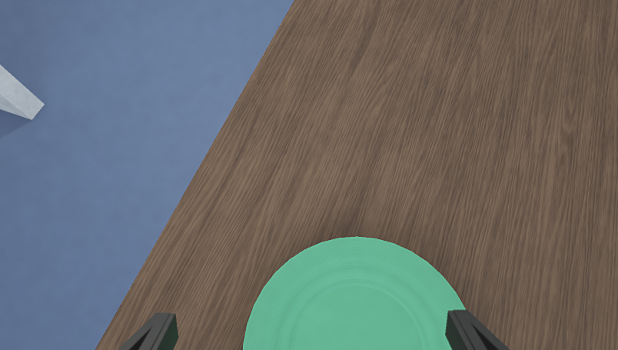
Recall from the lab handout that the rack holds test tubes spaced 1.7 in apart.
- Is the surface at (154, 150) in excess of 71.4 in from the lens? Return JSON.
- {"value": false}
